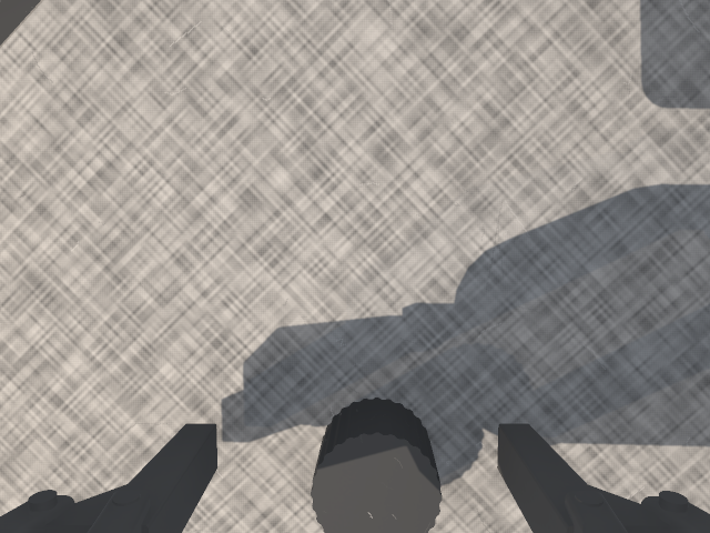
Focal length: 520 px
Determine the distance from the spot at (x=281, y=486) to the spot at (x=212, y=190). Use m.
Around 0.085 m.

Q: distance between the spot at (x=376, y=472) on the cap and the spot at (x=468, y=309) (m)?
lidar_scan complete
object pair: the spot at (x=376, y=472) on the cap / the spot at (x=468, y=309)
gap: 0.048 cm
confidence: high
It looks closer to 0.048 m, so I'd double-check that 0.048 cm.

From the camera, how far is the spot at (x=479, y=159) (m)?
Around 0.136 m.

